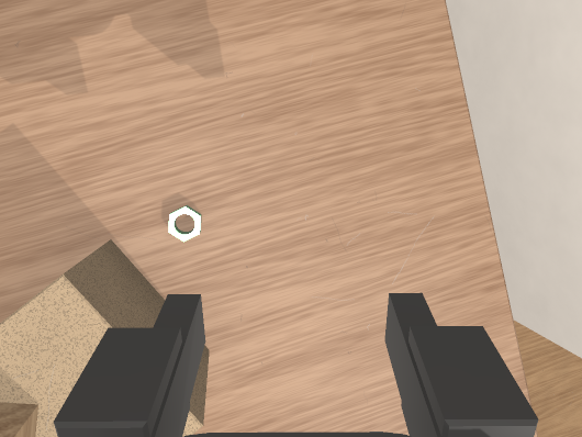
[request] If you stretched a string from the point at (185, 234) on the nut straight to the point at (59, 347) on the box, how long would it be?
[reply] I'd say 10.1 centimeters.
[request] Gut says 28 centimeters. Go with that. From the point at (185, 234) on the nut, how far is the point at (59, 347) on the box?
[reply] Straight line: 10.1 centimeters.
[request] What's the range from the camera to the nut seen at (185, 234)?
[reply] The camera is 29 centimeters from the nut seen at (185, 234).
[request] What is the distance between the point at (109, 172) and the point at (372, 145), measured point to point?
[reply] The distance is about 17 centimeters.
